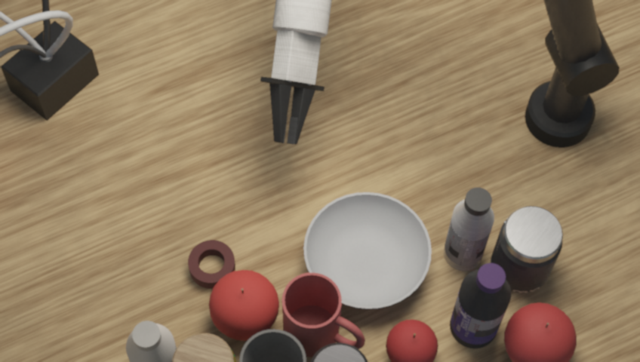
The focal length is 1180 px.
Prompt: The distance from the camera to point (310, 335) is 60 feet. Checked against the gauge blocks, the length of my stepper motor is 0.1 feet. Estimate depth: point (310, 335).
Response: 60 feet can't be right. It looks like about 4.3 feet.

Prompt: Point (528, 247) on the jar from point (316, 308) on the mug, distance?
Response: ~0.9 feet

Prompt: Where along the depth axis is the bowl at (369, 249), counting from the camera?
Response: ~4.7 feet

